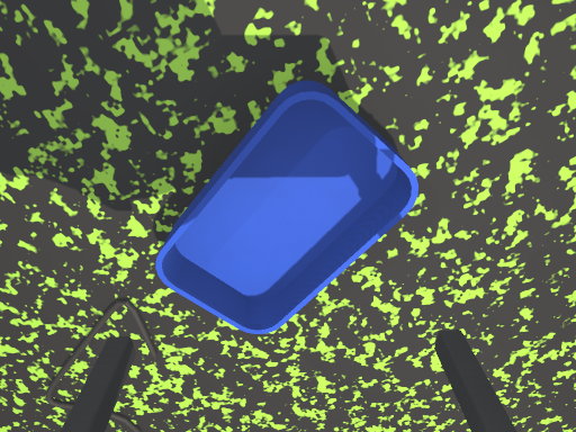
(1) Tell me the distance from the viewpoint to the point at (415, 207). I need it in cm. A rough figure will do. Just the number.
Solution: 20
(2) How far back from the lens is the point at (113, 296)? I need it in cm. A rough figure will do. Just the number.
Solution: 22
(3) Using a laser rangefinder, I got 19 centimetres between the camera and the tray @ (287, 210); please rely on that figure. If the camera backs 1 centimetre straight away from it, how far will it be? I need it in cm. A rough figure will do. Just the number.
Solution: 20
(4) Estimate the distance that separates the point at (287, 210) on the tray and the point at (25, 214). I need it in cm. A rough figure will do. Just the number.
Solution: 13
